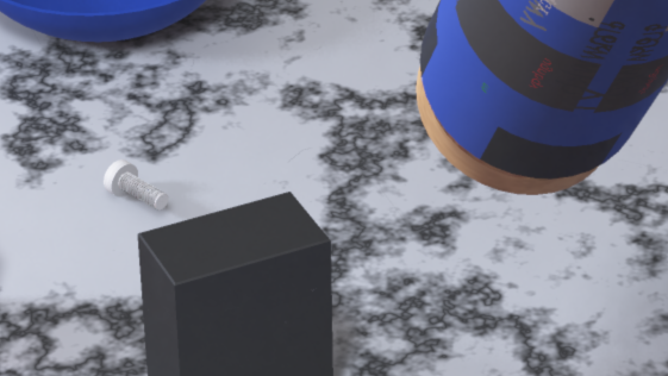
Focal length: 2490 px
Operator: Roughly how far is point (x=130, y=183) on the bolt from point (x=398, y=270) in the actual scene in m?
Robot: About 0.153 metres apart.
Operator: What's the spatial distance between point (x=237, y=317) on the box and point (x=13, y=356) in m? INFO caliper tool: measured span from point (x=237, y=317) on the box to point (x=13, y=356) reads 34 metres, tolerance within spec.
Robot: It looks closer to 0.144 metres, so I'd double-check that 34 metres.
